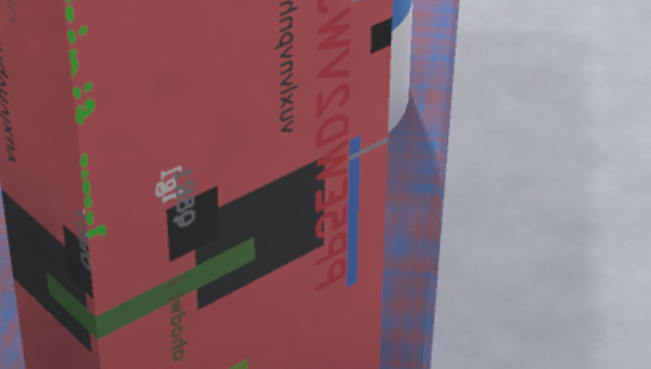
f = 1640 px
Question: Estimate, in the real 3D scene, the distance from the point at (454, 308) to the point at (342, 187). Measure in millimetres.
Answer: 1369

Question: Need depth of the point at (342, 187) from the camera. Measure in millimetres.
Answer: 403

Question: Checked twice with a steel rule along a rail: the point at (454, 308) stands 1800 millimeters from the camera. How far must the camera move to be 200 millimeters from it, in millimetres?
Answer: 1600

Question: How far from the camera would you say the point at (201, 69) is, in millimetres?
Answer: 359

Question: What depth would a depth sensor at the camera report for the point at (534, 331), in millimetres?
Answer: 1770

